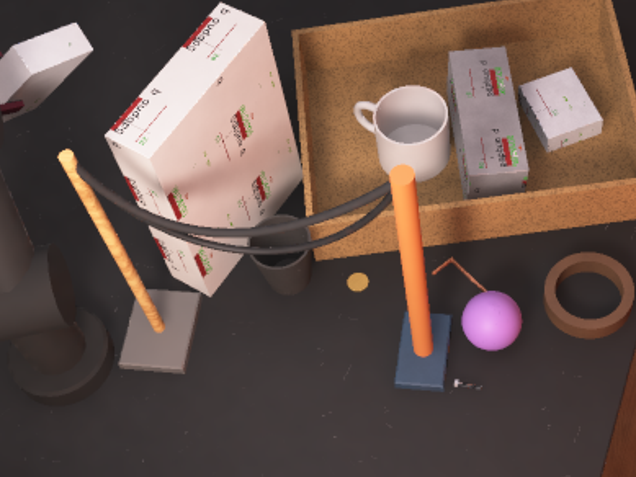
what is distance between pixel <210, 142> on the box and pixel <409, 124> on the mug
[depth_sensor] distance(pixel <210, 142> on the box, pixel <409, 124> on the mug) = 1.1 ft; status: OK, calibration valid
1.1 ft
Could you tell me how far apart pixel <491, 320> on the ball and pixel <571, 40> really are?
1.5 ft
